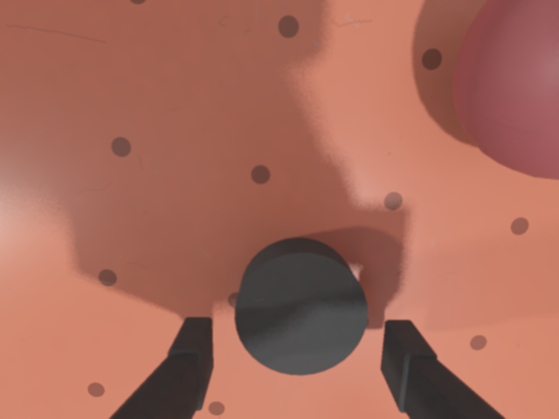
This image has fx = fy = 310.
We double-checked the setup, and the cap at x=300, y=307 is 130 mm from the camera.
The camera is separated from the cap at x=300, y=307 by 130 mm.
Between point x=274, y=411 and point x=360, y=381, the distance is 49 mm.
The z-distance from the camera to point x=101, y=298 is 152 mm.
